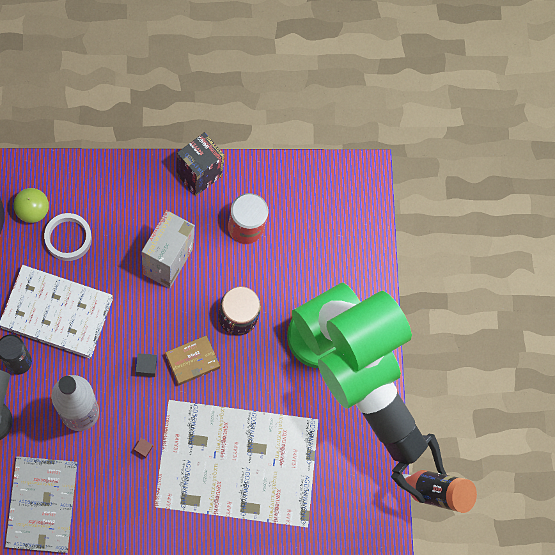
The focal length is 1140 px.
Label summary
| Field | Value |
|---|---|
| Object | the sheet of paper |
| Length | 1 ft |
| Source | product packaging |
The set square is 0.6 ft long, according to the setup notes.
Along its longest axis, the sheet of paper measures 1 ft.
